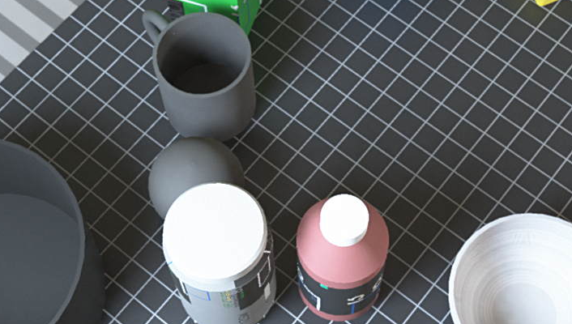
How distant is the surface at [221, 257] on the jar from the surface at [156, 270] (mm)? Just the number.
146

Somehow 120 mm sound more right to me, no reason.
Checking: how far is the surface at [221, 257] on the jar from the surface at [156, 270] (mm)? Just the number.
146

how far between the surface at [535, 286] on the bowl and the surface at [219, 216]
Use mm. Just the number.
255

